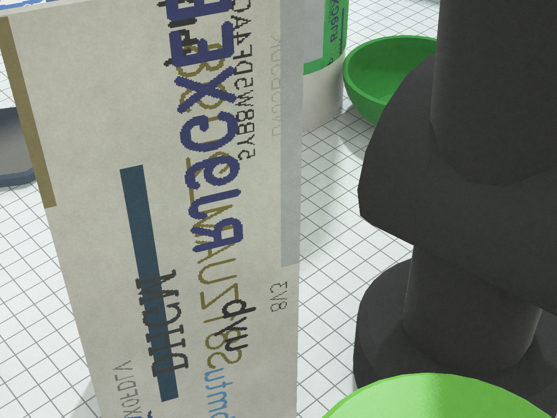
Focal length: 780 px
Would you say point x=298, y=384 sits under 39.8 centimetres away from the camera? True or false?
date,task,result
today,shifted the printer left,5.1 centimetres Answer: true
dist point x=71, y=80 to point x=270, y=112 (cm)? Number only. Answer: 5
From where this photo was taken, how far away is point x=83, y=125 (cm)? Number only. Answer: 17.7
